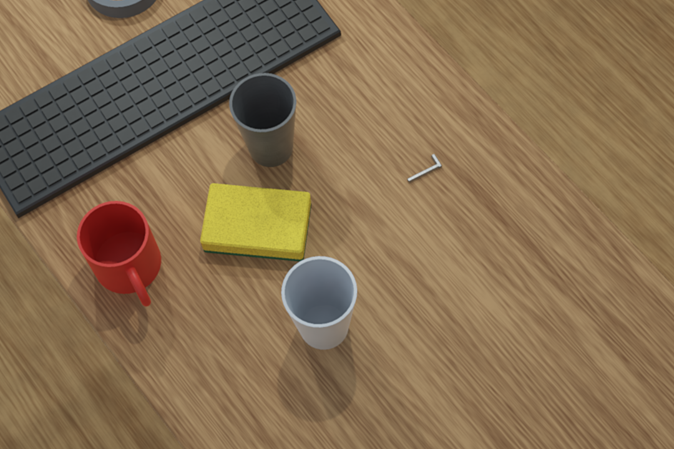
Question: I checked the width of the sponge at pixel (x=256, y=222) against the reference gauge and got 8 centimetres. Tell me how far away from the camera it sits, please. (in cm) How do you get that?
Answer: Physical size ≈ 8.0 cm, as given
Edges: (252, 256), (259, 188)
Size in pixels = sqrt((259 - 252)^2 + (256 - 188)^2) = 68 px
Focal length ≈ 1240 px
Depth = focal length * physical size / size in pixels = 1240 * 8.0 / 68 = 145.9 cm
